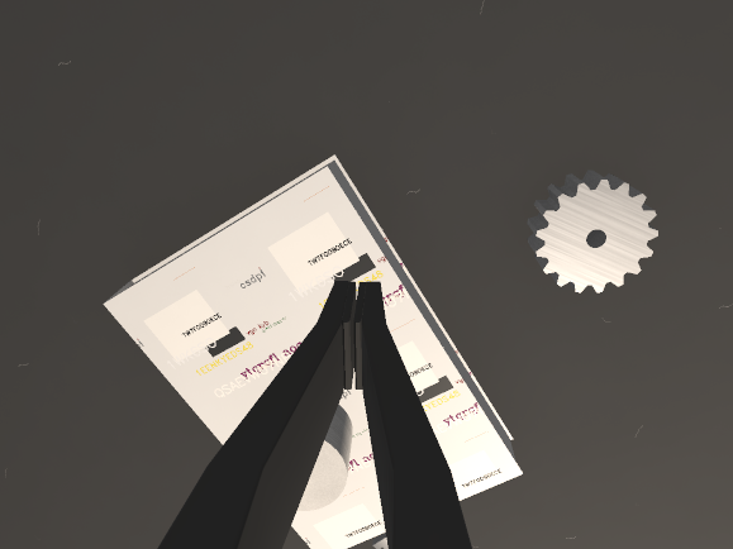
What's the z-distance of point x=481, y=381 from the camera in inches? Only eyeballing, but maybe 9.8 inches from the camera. 12
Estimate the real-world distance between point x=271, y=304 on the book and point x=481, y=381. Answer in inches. 4.9
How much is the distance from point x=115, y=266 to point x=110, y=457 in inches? 5
